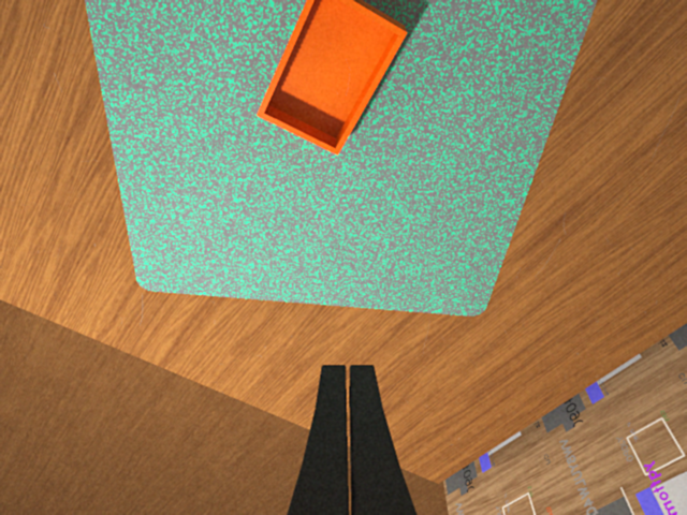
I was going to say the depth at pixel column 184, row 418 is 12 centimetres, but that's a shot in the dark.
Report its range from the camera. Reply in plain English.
Approximately 188.4 centimetres.
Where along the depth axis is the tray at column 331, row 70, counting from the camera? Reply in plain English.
Around 40 centimetres.
